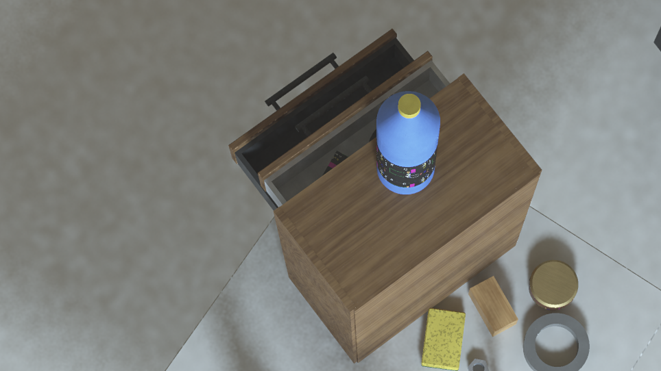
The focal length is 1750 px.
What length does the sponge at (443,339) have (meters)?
0.1
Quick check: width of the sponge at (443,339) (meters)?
0.06
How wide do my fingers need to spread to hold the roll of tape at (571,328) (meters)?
0.11
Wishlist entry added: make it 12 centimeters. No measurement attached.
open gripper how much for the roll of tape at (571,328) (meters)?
0.11
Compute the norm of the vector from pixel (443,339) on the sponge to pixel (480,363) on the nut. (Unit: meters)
0.08
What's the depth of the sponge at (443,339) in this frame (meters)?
3.04
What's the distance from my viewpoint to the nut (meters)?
3.04
